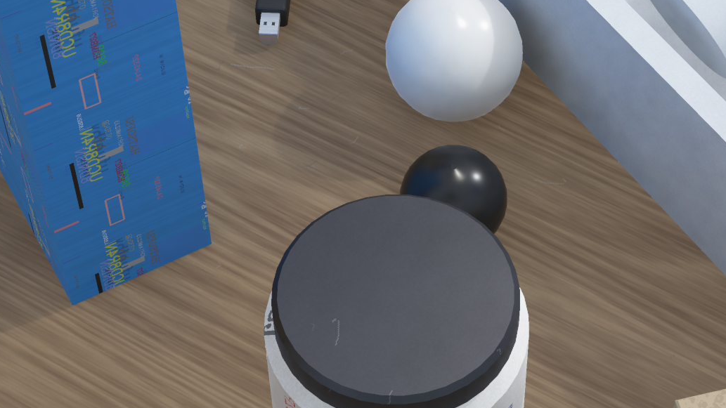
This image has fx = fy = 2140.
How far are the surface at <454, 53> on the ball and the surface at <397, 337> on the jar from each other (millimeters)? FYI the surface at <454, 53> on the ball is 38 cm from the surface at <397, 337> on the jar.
380

